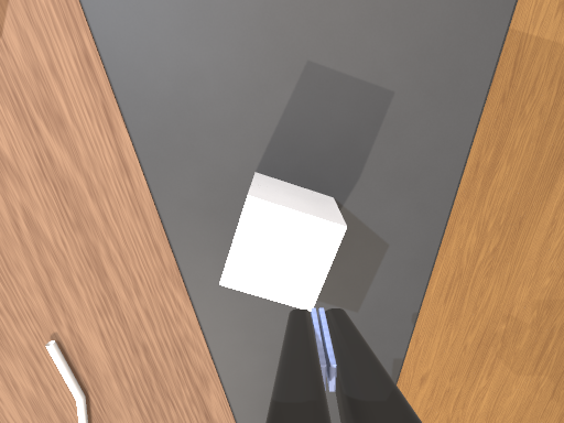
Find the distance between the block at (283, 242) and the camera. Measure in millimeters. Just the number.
145
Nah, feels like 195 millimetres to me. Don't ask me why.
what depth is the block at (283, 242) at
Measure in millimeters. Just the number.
145
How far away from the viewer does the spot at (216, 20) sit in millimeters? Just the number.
157
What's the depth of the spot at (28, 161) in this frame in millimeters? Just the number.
176
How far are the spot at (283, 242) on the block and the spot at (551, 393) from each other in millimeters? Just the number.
1437
